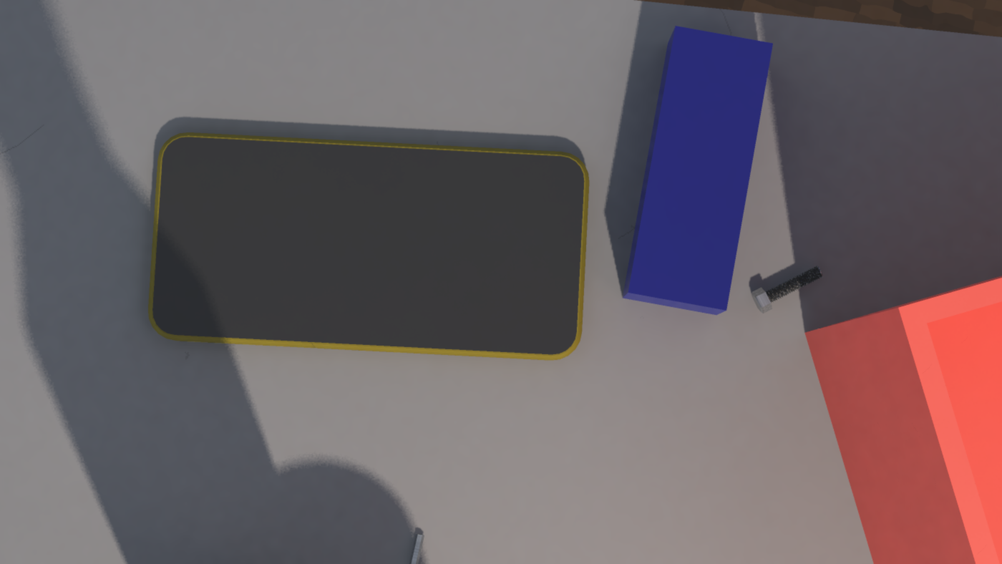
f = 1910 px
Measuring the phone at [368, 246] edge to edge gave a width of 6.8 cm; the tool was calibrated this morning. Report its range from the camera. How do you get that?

Real size ~ 6.8 cm (your figure)
Edge pixels: (363, 350), (374, 142)
Size in the image = sqrt((374 - 363)**2 + (350 - 142)**2) = 208 px
Distance = focal length * real size / size in the image = 1910 * 6.8 / 208 = 62.4 cm
